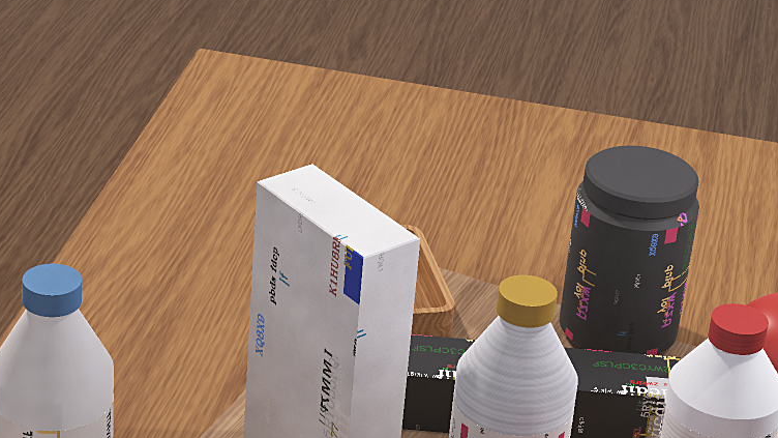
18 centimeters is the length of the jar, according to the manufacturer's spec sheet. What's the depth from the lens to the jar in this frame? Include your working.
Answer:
Actual size = 18.0 cm (as stated)
Edges: (616, 351), (645, 147)
Size in pixels = √((645 - 616)² + (351 - 147)²) = 206 px
Focal length ≈ 2220 px
Distance = focal length × actual size / size in pixels = 2220 × 18.0 / 206 = 194.0 cm
